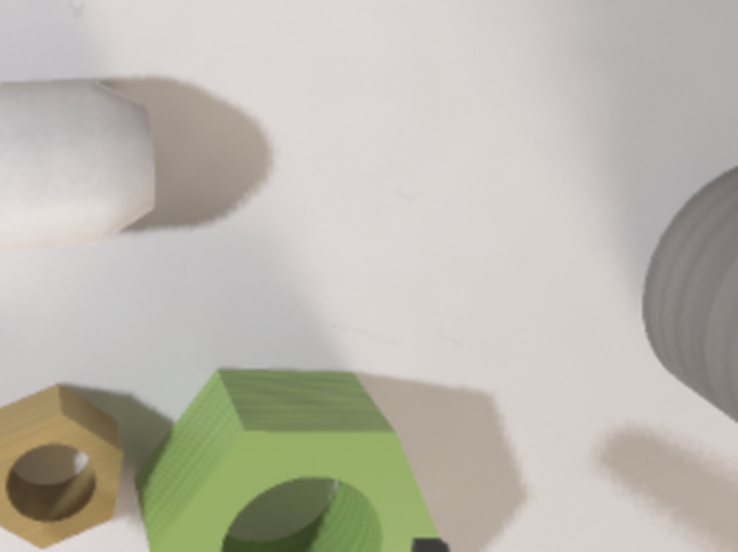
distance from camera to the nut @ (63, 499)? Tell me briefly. Around 0.153 m.
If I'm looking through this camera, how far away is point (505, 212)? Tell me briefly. It's roughly 0.166 m from the lens.
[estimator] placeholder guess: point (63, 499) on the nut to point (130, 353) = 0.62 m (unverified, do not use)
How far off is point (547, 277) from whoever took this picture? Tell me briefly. The depth is 0.173 m.
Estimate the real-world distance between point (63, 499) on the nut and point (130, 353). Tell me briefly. 0.024 m
